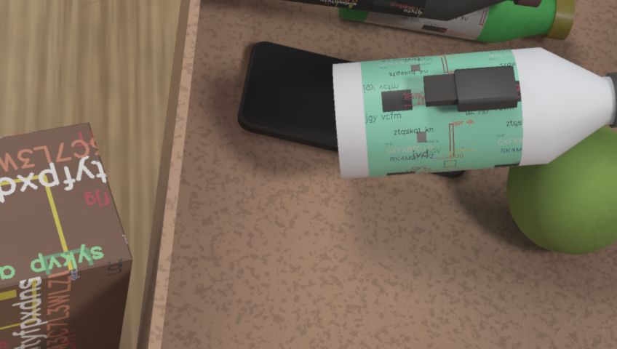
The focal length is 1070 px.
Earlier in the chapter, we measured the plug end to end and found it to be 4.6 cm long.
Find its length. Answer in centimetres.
4.6 cm
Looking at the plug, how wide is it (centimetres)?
2.3 cm
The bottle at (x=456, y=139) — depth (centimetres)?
55.6 cm
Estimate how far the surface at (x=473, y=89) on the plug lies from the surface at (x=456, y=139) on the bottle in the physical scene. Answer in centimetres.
3.1 cm
